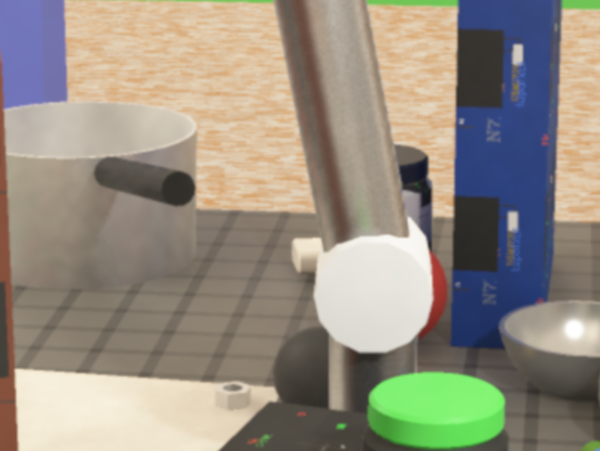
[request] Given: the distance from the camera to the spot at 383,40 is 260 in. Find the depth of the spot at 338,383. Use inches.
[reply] 55
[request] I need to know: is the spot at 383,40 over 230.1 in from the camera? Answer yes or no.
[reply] yes
